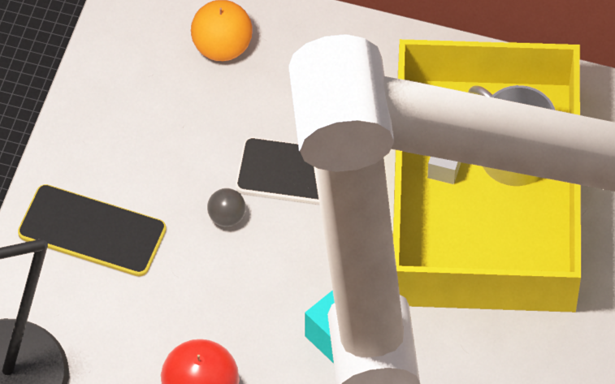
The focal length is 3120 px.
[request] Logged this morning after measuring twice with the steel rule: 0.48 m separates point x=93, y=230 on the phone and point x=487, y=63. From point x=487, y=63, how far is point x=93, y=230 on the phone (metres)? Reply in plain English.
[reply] The segment joining point x=93, y=230 on the phone and point x=487, y=63 has a length of 0.48 m.
